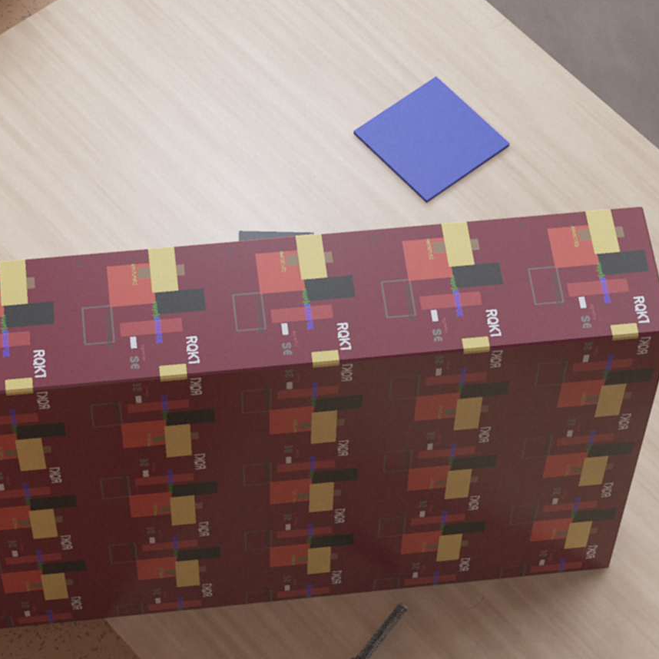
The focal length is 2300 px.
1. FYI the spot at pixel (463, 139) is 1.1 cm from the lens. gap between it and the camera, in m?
That 1.1 cm doesn't fit this picture. I'd estimate 1.098 m.
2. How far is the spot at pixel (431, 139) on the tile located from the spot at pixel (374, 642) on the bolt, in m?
0.266 m
